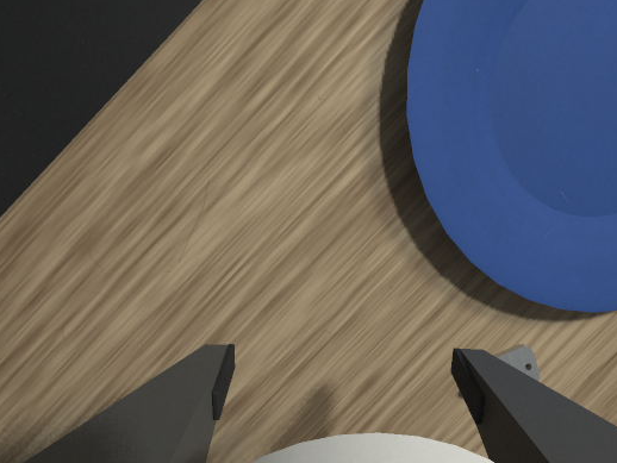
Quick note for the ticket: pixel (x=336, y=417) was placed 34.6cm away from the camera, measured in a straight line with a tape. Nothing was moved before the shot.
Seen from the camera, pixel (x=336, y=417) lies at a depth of 34.6cm.
